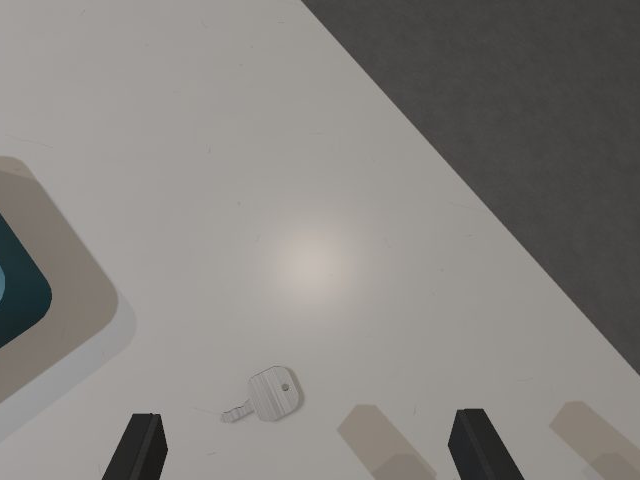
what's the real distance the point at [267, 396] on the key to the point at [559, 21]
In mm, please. 1994 millimeters.
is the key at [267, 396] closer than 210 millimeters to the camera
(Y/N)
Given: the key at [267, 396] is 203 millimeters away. Y.
